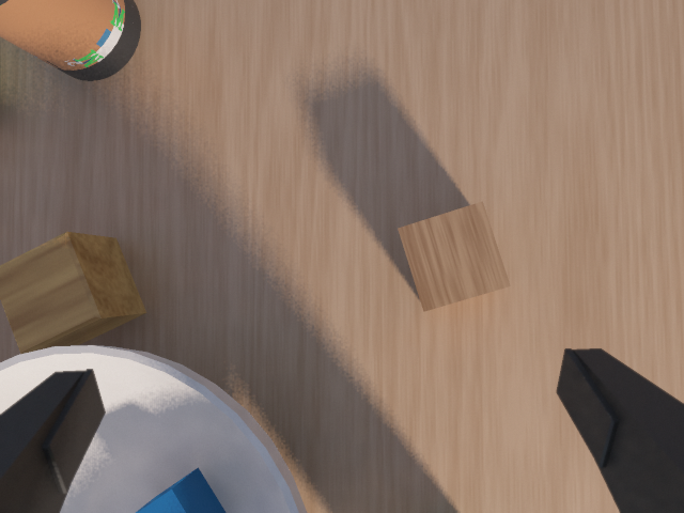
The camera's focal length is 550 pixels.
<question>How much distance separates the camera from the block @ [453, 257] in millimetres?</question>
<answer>It's about 218 millimetres away.</answer>
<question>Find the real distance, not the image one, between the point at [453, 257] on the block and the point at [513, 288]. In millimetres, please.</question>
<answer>I get 47 millimetres.</answer>
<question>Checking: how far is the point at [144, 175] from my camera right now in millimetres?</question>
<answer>Looks like 278 millimetres.</answer>
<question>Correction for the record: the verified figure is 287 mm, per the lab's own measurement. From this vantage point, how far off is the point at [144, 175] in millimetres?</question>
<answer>The depth is 287 millimetres.</answer>
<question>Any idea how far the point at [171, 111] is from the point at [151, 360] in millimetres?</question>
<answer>It comes to 138 millimetres.</answer>
